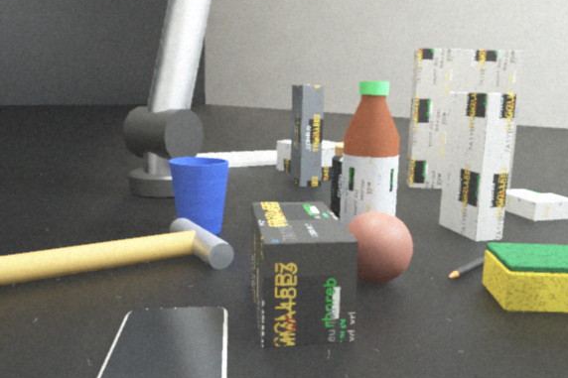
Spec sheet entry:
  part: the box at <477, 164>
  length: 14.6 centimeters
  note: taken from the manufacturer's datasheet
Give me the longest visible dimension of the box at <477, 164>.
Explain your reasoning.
True size: about 14.6 cm (from the question)
There's nothing to calculate: the length is 14.6 cm.
